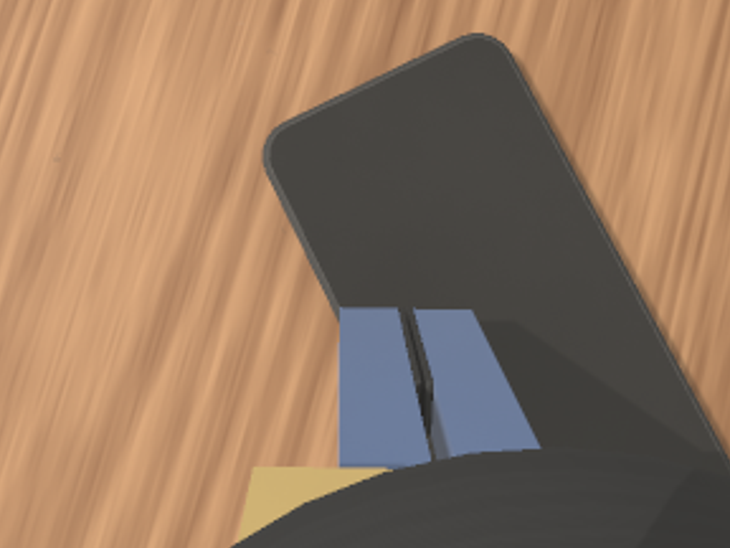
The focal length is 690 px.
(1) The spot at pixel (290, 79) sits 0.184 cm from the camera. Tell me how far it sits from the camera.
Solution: Roughly 0.184 m. The 0.184 cm figure must have the wrong number or unit.
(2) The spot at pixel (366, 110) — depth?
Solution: 0.176 m
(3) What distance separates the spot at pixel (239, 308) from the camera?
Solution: 0.182 m
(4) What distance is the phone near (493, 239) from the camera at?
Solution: 0.177 m
